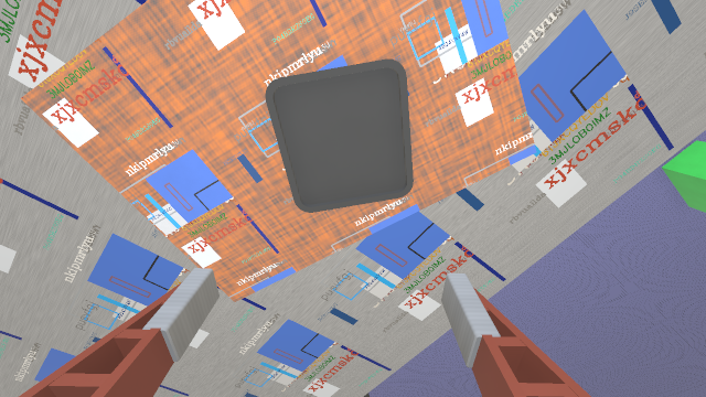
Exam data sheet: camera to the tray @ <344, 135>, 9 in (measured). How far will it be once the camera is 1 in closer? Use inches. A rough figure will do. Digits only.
8

